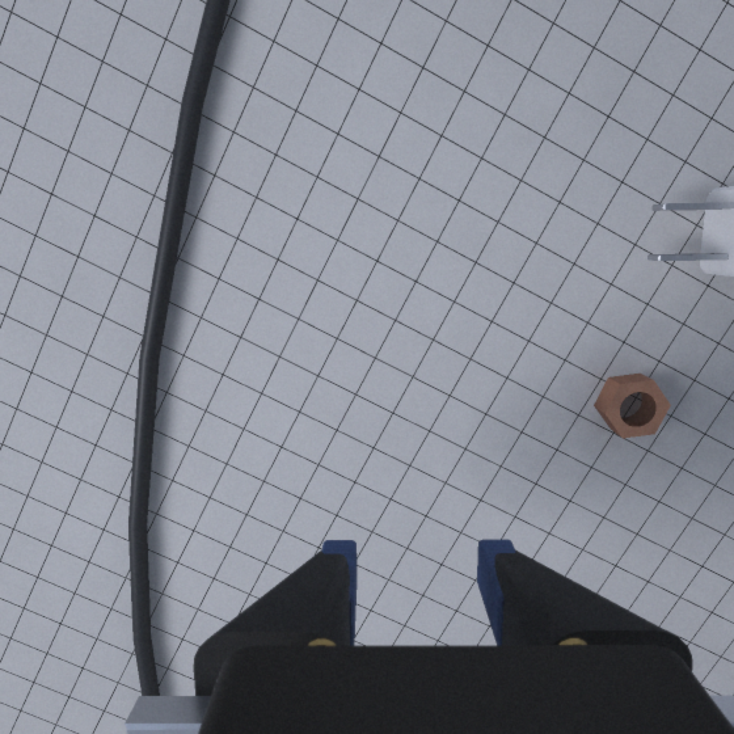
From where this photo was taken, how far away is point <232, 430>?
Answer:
171 mm
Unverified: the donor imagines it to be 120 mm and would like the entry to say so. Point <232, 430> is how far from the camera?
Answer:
171 mm
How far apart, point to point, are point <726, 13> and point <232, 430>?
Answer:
173 mm
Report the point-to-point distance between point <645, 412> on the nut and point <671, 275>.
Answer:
39 mm
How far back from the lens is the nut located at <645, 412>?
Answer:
167 mm
